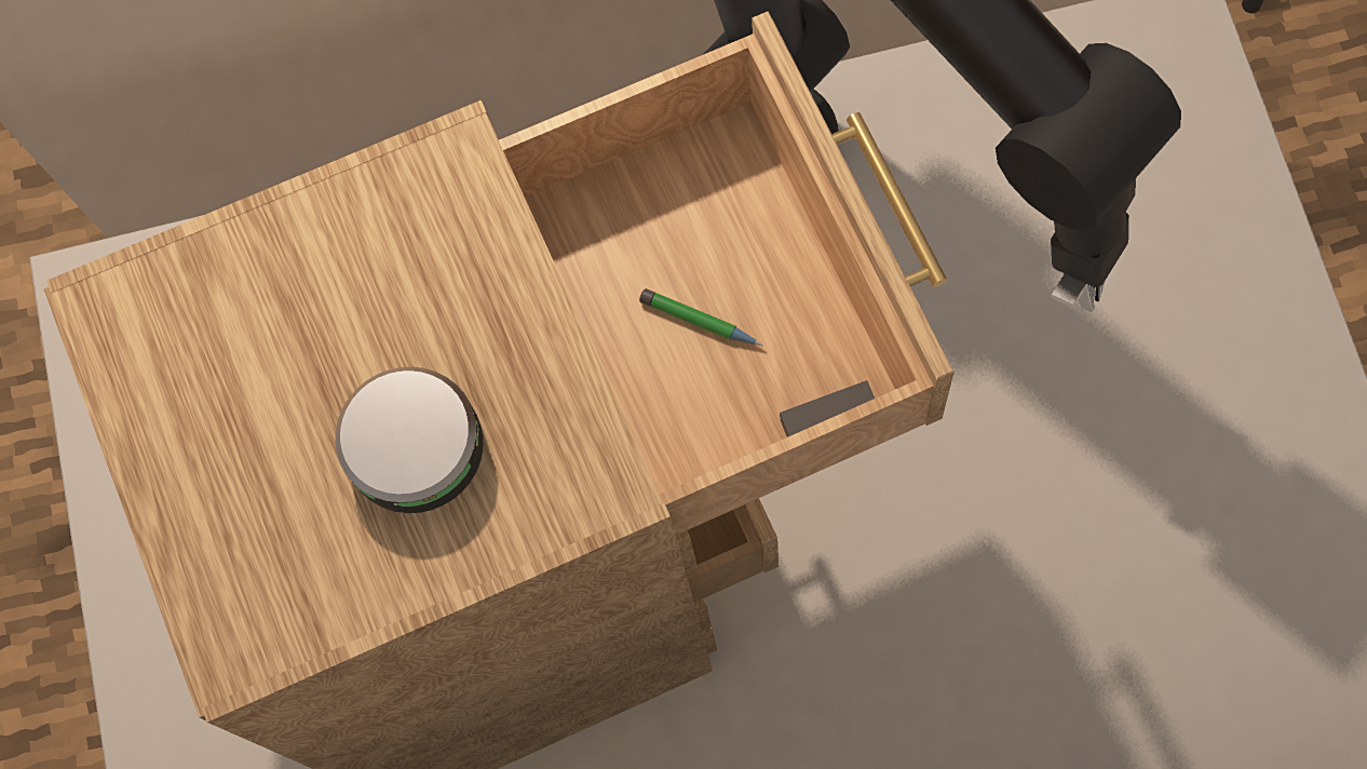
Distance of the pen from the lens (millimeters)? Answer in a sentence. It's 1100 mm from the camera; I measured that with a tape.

That's 1100 mm.

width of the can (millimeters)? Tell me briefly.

78 mm

